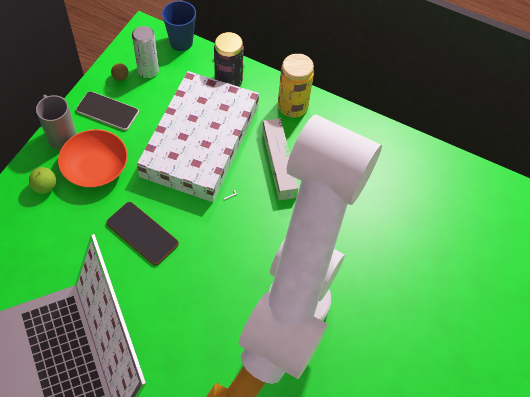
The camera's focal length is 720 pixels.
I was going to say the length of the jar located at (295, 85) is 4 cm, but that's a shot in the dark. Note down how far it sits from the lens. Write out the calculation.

Real size ~ 15.7 cm
Opposite edges: (292, 117), (299, 53)
Size in the image = sqrt((299 - 292)**2 + (117 - 53)**2) = 64 px
Depth = focal length * real size / size in the image = 720 * 15.7 / 64 = 176.6 cm
